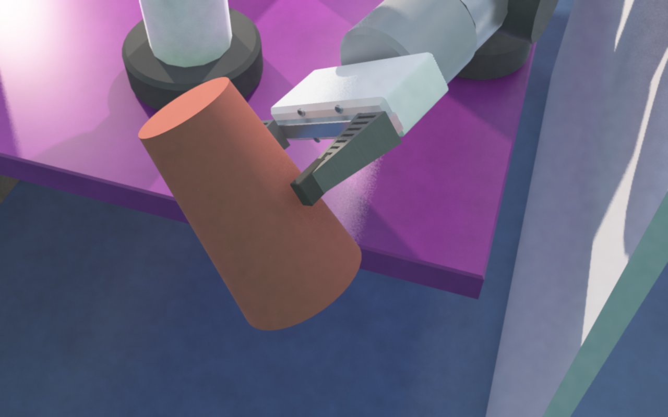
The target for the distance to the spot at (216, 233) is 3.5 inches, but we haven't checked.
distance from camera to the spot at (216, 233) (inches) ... 13.7
